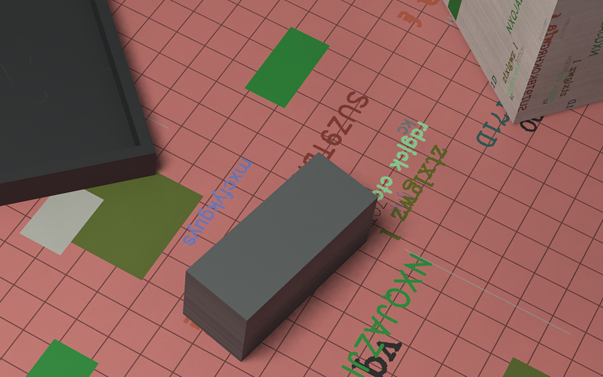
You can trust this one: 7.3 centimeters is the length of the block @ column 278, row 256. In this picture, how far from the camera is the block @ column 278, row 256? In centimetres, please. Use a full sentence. Relative to the camera, the block @ column 278, row 256 sits at a depth of 48.5 centimeters.
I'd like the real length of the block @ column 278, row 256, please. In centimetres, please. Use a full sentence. Along its longest axis, the block @ column 278, row 256 measures 7.3 centimeters.
